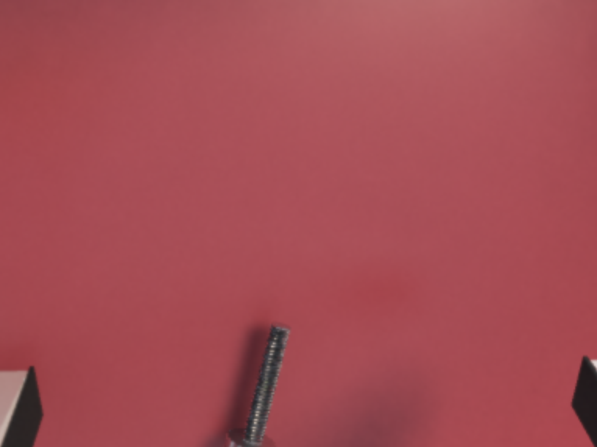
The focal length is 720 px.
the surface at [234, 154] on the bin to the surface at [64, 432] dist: 5.8 cm
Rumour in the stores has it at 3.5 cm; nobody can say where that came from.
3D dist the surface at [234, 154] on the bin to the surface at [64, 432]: 5.8 cm
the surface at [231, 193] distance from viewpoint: 13.2 cm
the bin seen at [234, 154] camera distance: 13.1 cm
